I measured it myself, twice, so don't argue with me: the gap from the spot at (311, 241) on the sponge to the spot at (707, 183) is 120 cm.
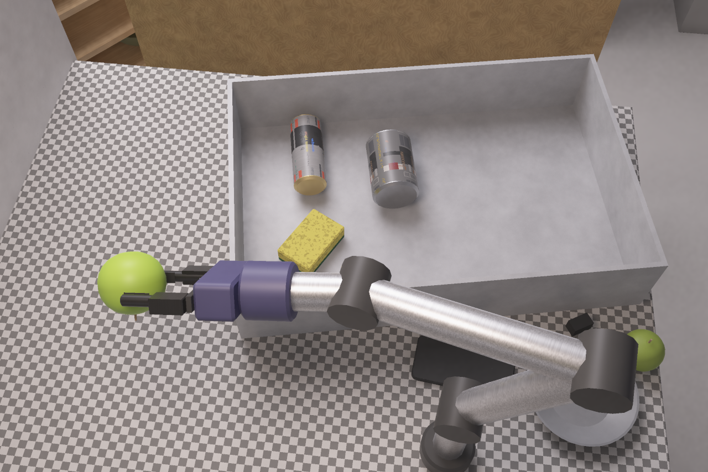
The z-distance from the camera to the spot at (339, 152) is 107 cm.
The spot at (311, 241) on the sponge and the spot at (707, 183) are 120 cm apart.
